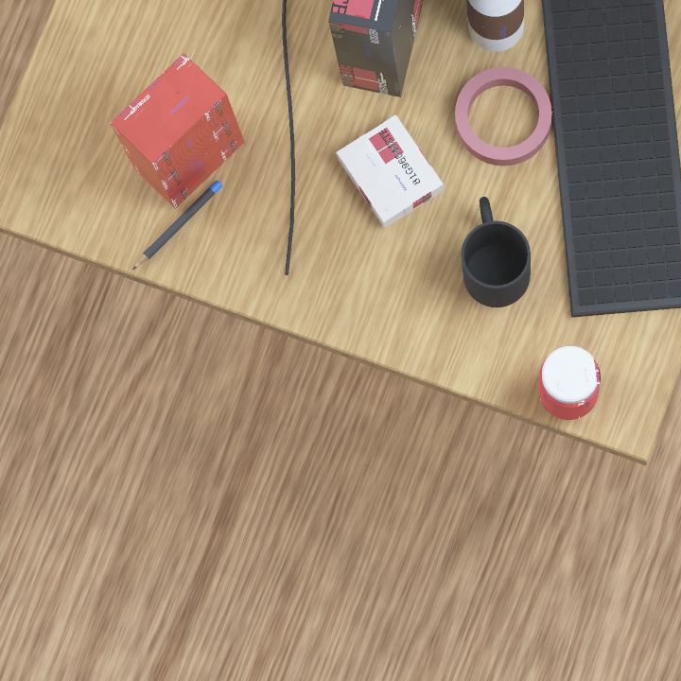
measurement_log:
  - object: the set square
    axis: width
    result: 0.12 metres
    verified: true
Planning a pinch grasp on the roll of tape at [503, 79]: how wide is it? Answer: 0.1 metres.
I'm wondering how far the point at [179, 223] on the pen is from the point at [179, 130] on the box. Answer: 0.17 metres.
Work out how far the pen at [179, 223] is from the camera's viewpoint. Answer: 2.74 metres.
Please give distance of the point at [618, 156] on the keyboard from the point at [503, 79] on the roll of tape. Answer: 0.15 metres.
